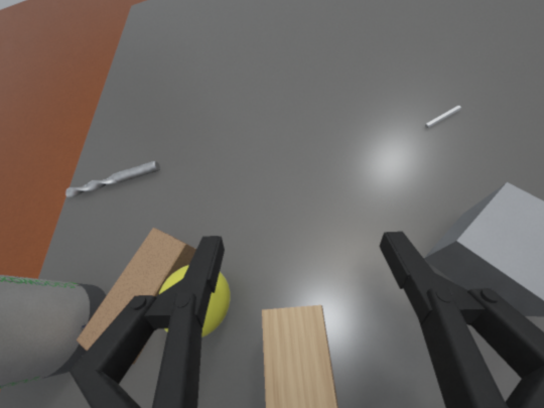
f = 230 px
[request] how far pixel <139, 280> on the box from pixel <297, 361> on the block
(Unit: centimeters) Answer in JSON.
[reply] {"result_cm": 10.8}
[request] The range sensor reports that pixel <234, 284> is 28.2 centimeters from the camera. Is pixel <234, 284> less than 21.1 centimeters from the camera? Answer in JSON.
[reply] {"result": false}
